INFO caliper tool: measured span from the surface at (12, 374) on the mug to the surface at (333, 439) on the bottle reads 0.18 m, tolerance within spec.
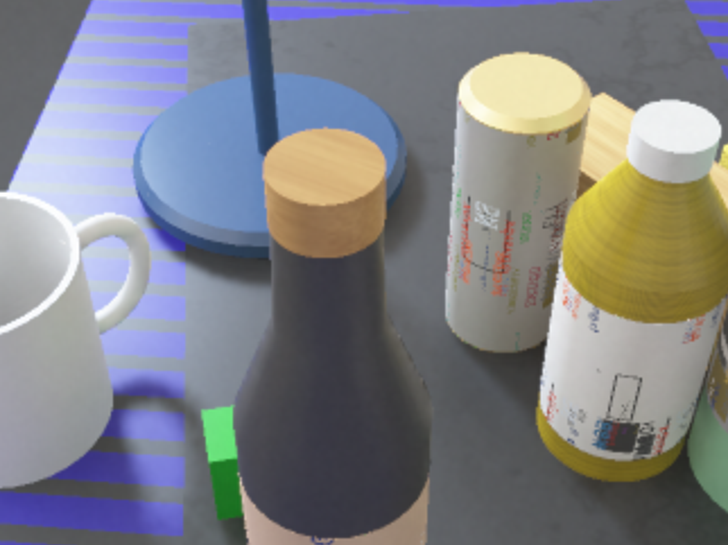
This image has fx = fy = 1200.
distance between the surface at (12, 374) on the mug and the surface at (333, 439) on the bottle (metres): 0.18
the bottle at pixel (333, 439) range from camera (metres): 0.318
